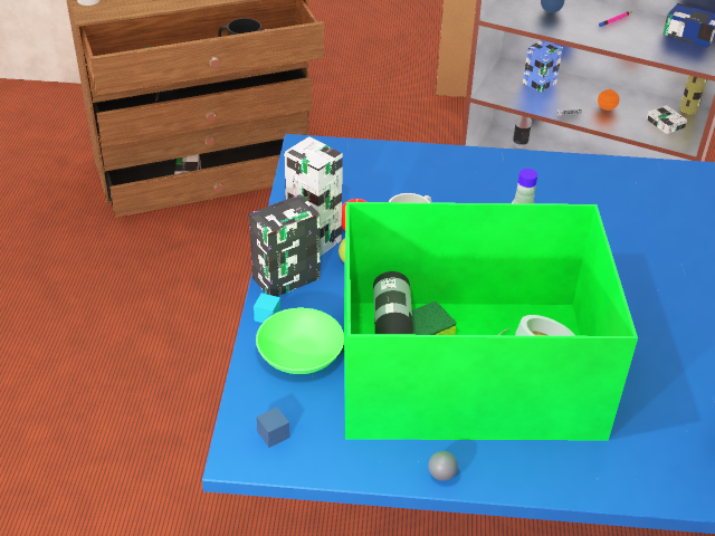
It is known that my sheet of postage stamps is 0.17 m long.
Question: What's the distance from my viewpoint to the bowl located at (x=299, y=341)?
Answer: Roughly 1.7 m from the viewpoint.

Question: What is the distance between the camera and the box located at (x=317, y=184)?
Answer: I'd estimate 1.75 m.

